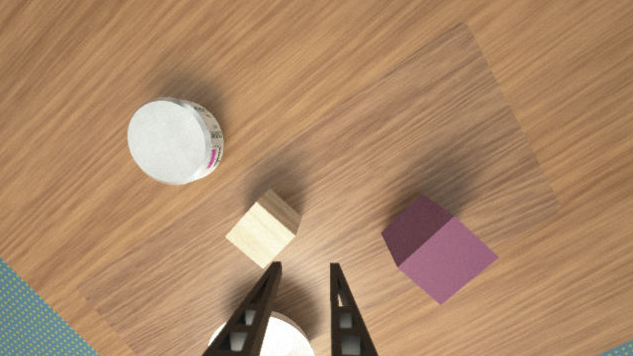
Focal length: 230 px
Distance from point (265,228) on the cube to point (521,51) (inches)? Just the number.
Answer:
11.6
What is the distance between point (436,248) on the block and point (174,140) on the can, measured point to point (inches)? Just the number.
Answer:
10
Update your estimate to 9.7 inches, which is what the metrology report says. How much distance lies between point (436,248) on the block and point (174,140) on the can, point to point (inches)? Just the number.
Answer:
9.7
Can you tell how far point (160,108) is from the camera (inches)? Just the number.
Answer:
8.3
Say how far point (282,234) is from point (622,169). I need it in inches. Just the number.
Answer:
13.3
